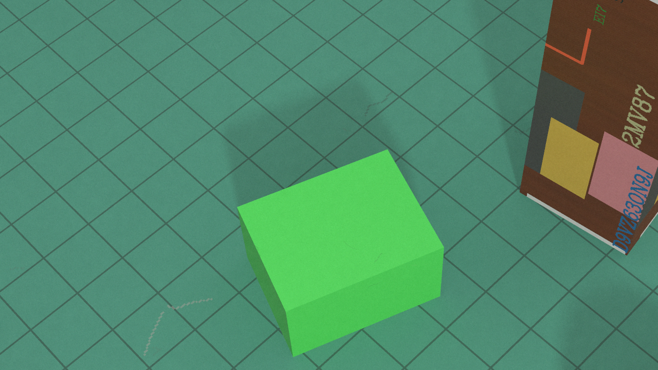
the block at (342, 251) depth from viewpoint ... 11.5 in
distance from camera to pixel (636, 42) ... 10 in
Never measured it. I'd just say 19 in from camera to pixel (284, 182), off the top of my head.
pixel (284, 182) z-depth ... 13.3 in
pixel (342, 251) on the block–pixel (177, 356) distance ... 2.2 in
